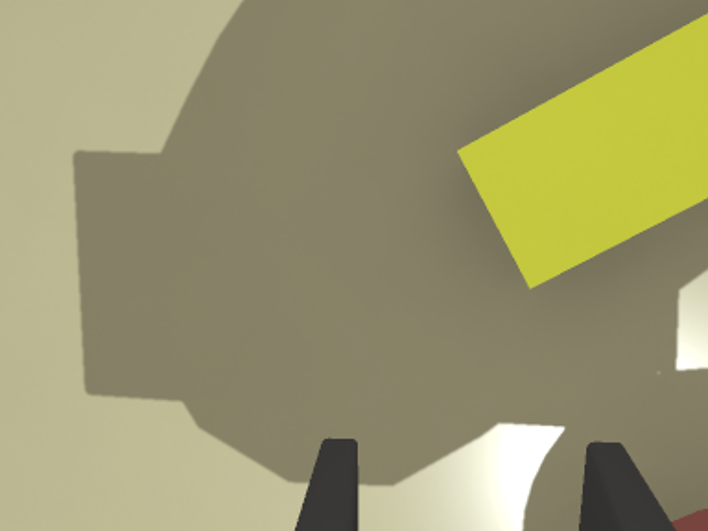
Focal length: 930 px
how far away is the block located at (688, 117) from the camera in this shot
6.7 in
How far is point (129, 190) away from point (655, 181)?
4.4 in
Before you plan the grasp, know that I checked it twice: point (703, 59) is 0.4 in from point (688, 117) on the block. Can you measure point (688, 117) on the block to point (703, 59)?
0.4 in
